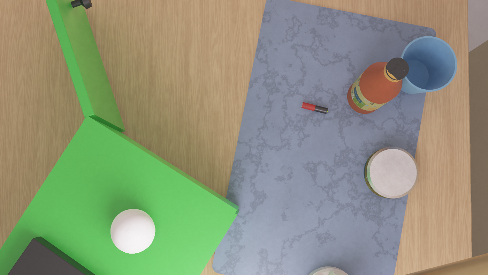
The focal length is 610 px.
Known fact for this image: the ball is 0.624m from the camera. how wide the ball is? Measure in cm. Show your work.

Distance ≈ 62.4 cm, as given
Edges: (110, 231), (154, 231)
Size in the image = 154 − 110 = 44 px
Actual size = distance × size in the image ÷ focal length = 62.4 × 44 ÷ 610 = 4.5 cm
